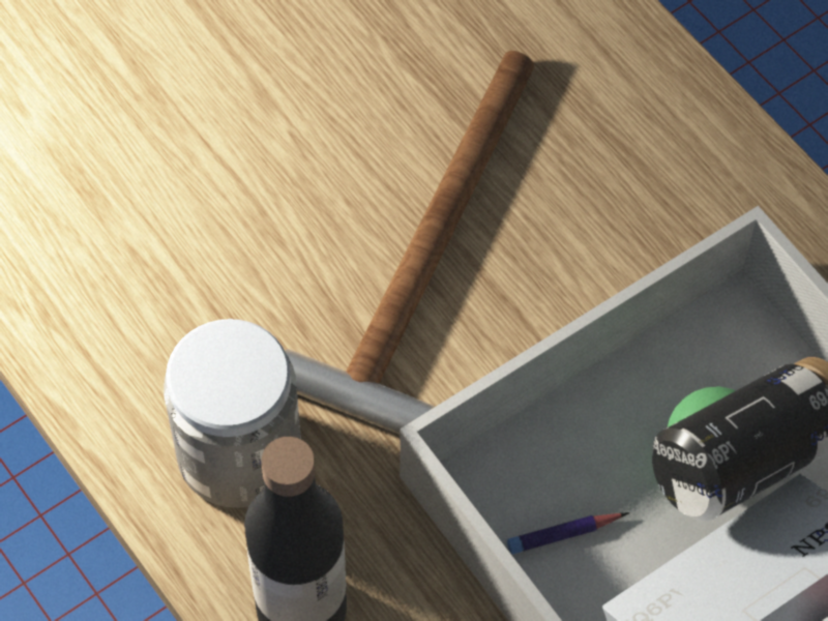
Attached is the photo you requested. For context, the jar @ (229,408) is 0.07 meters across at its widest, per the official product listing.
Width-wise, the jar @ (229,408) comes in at 0.07 meters.
